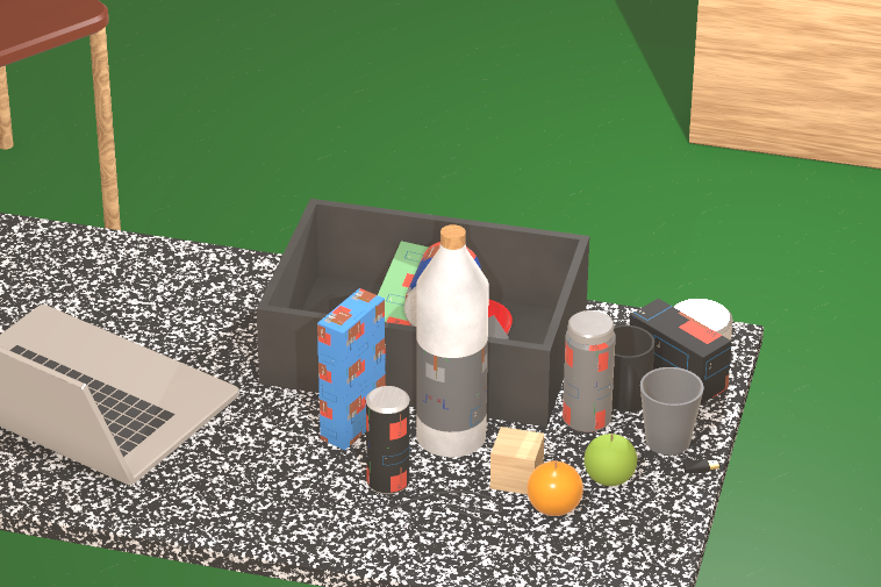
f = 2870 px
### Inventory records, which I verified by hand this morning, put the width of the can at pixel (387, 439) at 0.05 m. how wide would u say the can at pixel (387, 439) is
Based on your figure, 0.05 m.

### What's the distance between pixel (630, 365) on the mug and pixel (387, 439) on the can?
It comes to 0.33 m.

